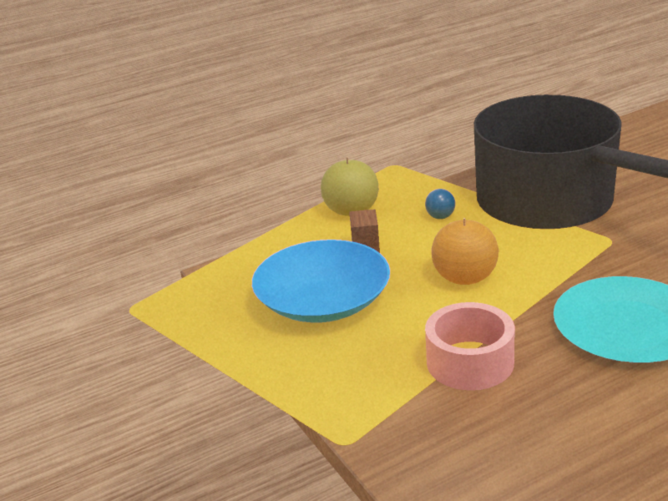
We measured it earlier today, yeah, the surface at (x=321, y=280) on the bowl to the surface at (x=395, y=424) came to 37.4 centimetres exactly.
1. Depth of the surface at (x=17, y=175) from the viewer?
around 394.7 centimetres
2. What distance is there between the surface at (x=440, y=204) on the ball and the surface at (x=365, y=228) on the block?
around 17.2 centimetres
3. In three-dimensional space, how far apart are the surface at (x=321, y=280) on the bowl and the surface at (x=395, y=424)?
37.4 centimetres
